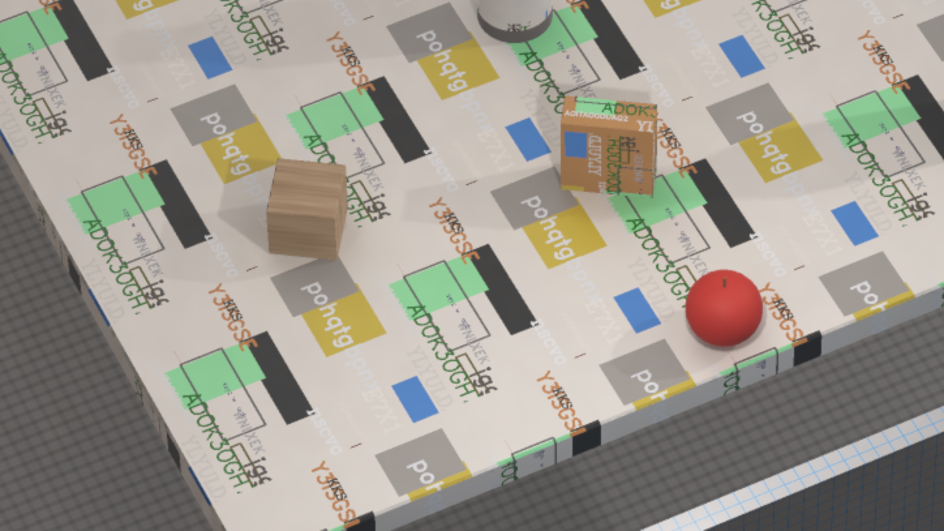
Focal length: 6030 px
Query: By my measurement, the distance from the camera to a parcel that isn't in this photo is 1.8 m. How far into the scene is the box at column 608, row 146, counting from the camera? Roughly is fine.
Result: ~4.7 m
